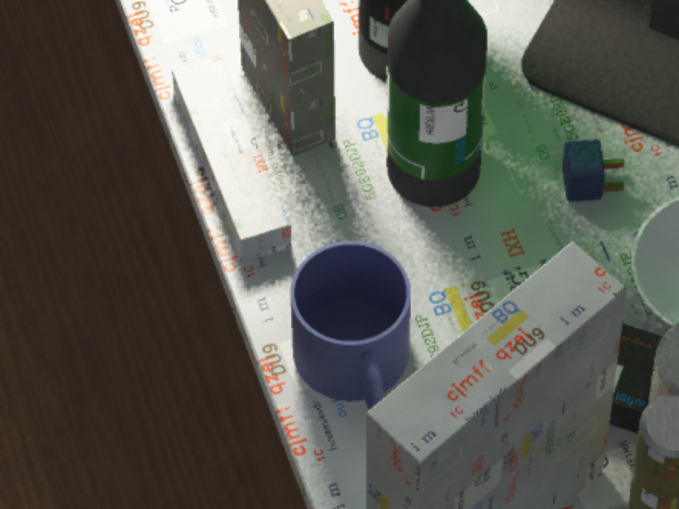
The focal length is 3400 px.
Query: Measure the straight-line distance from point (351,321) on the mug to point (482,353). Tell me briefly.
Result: Straight-line distance, point (351,321) on the mug to point (482,353): 0.34m.
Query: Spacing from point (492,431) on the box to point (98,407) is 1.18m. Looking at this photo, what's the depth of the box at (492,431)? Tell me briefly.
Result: The scene depth at the box at (492,431) is 2.36m.
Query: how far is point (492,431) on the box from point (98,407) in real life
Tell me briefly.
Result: From point (492,431) on the box to point (98,407) it is 1.18m.
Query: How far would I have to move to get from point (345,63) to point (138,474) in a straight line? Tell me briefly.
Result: Measured in 3D, the distance from point (345,63) to point (138,474) is 0.78m.
